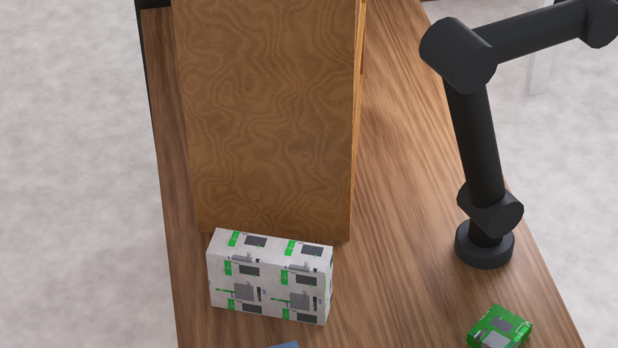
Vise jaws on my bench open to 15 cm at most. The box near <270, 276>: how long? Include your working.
Distance ≈ 167.6 cm
Edge pixels: (207, 265), (332, 286)
Apparent size = sqrt((332 - 207)^2 + (286 - 265)^2) = 127 px
Focal length ≈ 1040 px
Physical size = distance * apparent size / focal length = 167.6 * 127 / 1040 = 20.5 cm
